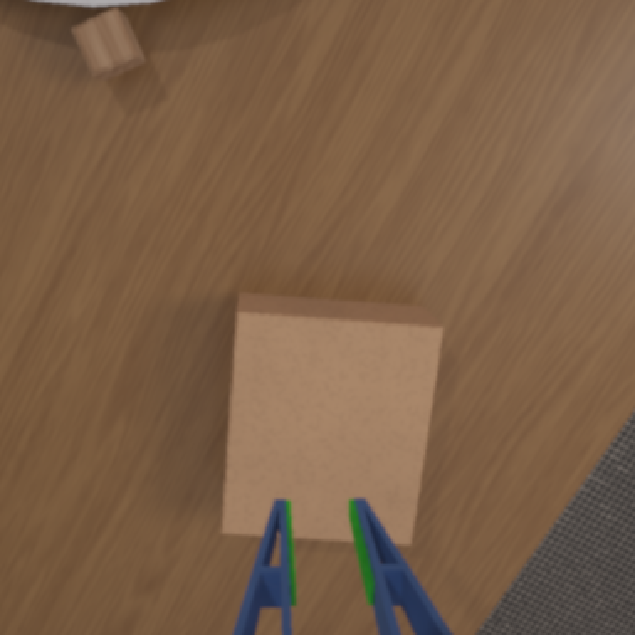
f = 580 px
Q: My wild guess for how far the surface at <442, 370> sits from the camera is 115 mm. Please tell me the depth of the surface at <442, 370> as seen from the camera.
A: About 268 mm.
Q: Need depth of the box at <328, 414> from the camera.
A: Estimated at 237 mm.
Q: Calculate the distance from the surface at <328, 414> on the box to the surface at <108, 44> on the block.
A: About 163 mm, straight-line.
